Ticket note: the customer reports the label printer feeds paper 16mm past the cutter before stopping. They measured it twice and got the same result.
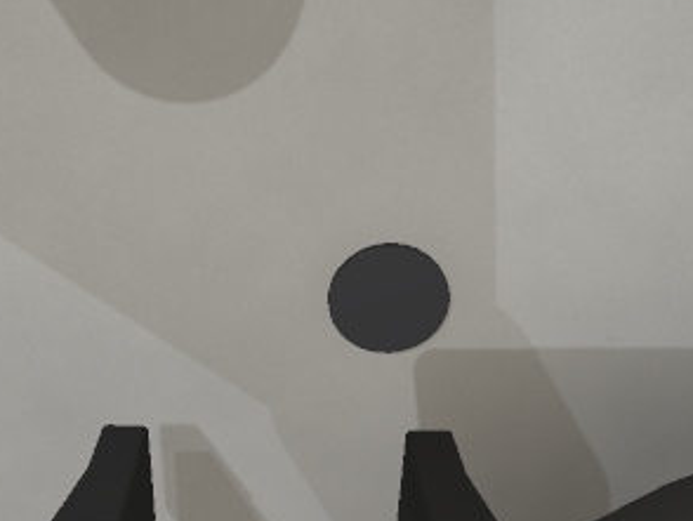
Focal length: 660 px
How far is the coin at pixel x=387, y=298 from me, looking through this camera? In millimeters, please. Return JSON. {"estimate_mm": 110}
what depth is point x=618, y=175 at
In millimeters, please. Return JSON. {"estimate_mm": 106}
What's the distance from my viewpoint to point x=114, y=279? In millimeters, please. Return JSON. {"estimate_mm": 107}
